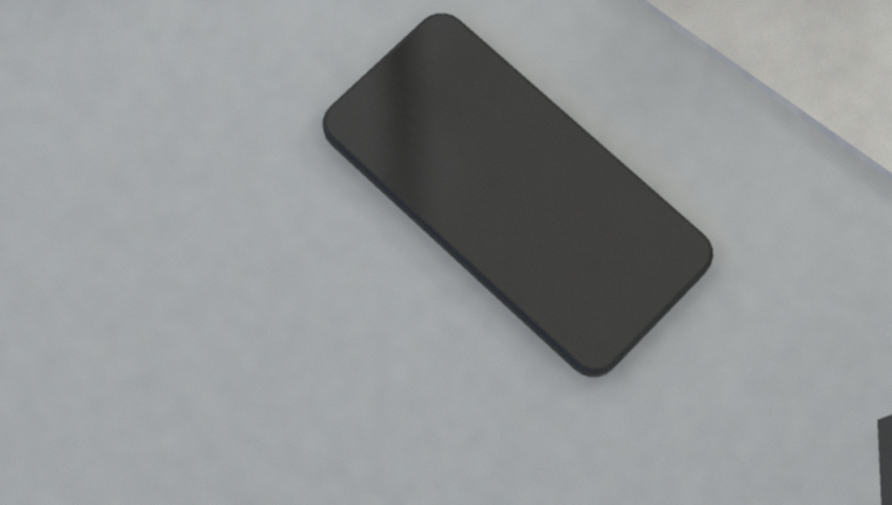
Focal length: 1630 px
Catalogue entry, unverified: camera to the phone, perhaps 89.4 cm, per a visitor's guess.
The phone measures 7.5 cm across.
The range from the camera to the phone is 64.5 cm.
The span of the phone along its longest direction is 15.4 cm.
